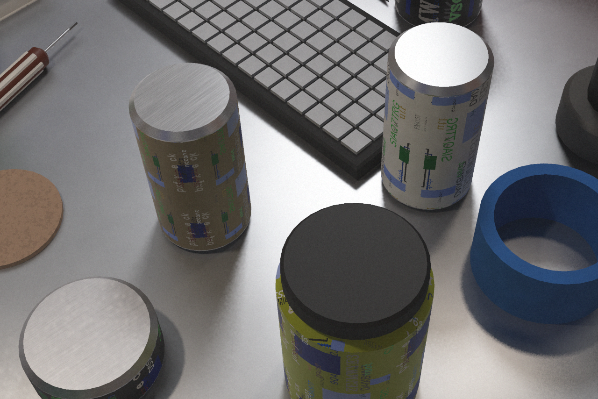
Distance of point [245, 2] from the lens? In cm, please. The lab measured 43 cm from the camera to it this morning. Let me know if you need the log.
43 cm
